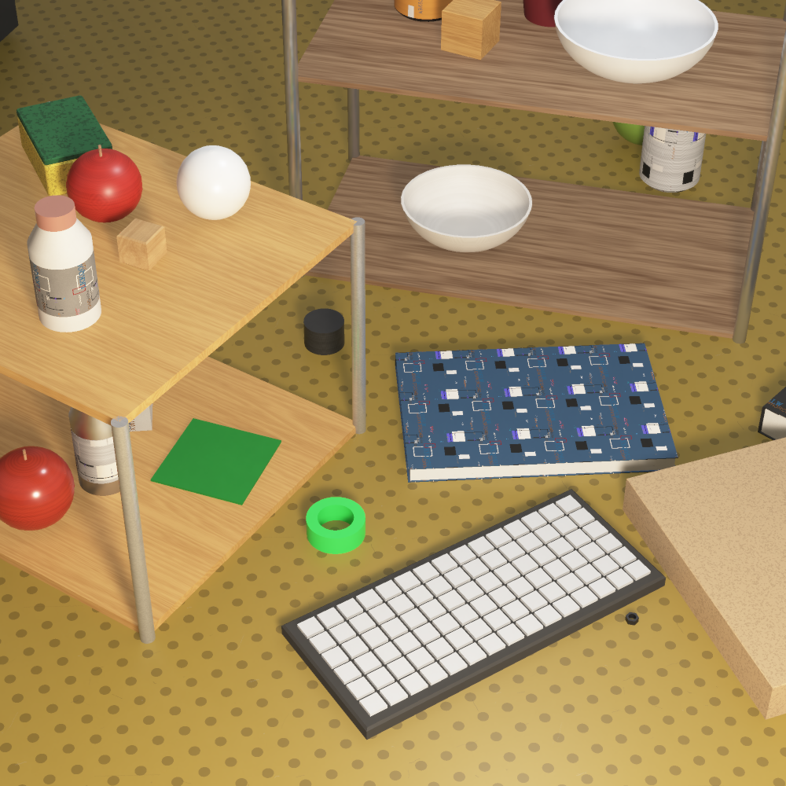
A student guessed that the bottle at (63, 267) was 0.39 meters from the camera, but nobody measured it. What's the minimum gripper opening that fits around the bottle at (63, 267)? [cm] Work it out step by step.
Distance from the camera ~ 129.3 cm
Edge pixels: (31, 268), (94, 259)
Span in the image = sqrt((94 - 31)**2 + (268 - 259)**2) = 64 px
Focal length ~ 1690 px
Physical span = distance from the camera * span in the image / focal length = 129.3 * 64 / 1690 = 4.9 cm
